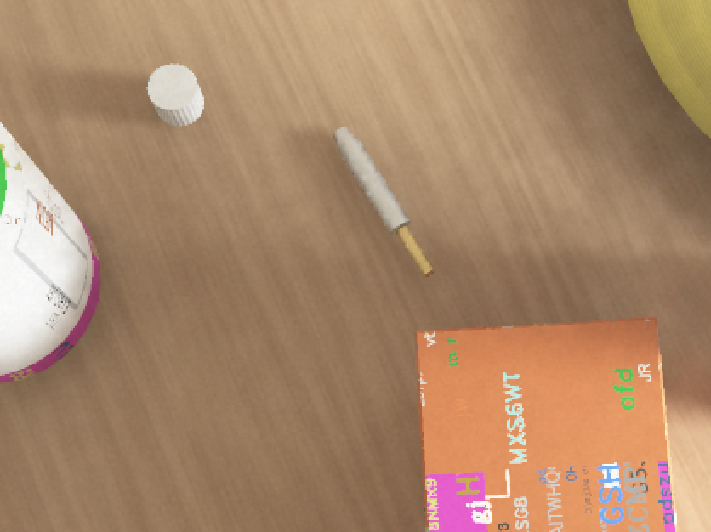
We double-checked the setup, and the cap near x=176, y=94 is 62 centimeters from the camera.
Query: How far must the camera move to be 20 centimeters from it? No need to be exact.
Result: 42 centimeters
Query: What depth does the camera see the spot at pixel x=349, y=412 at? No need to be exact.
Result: 60 centimeters
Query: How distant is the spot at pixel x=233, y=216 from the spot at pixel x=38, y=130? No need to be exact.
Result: 9 centimeters
